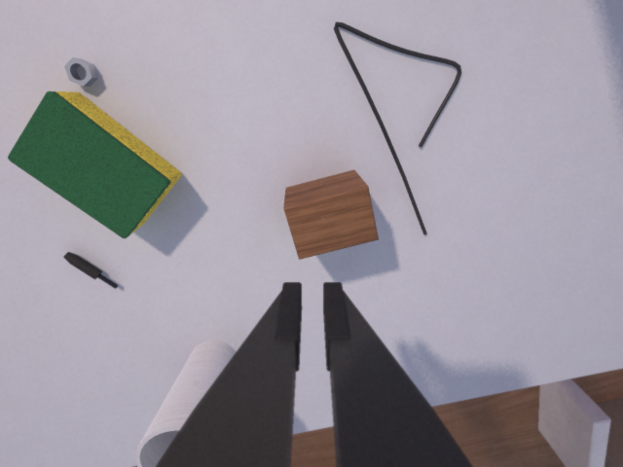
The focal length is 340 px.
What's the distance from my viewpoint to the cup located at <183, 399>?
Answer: 26.1 cm
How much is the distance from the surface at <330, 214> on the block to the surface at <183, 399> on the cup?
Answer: 18.1 cm
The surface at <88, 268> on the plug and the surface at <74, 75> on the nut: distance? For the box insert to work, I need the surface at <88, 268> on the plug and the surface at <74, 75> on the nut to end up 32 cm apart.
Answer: 15.2 cm
